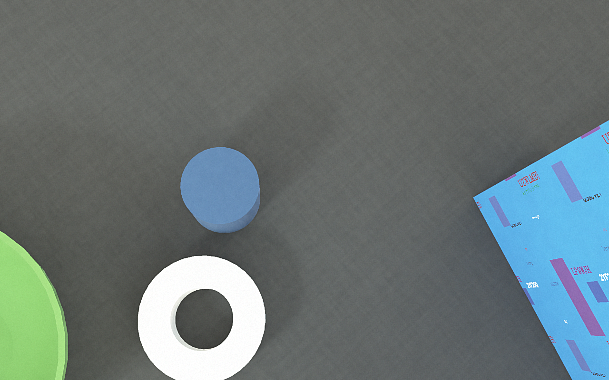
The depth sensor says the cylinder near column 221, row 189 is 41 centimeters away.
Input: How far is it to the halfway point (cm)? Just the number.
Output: 20.5
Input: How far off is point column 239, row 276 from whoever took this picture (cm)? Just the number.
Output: 42.5
